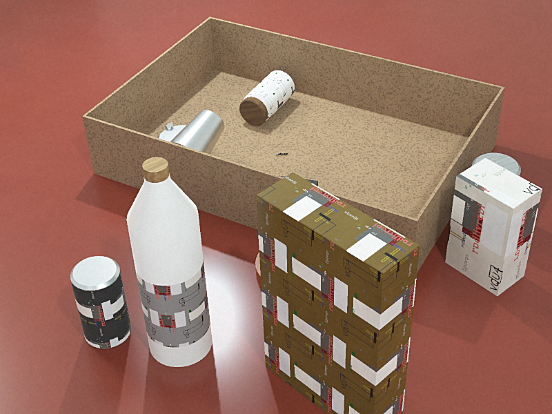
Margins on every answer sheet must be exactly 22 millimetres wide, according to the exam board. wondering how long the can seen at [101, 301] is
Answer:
Probably 132 millimetres.
